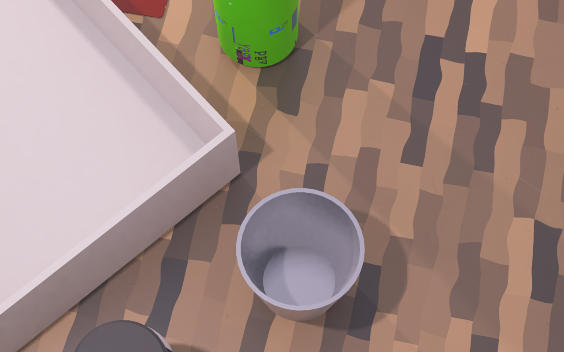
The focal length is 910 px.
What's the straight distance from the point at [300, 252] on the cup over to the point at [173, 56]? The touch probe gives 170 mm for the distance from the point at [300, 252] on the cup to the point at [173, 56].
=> 170 mm
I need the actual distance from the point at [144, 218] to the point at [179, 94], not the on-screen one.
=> 85 mm
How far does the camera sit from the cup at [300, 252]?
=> 579 mm
